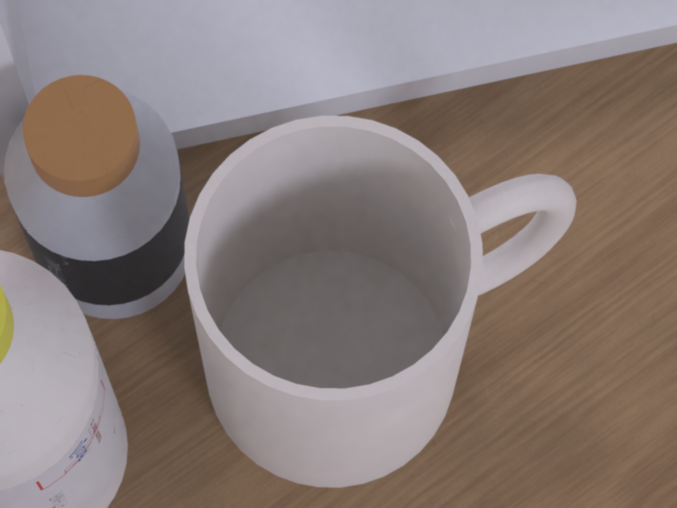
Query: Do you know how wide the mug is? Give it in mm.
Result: Approximately 83 mm.
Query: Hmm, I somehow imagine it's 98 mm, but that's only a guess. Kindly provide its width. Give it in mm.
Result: Approximately 83 mm.
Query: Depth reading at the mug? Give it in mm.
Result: Approximately 641 mm.
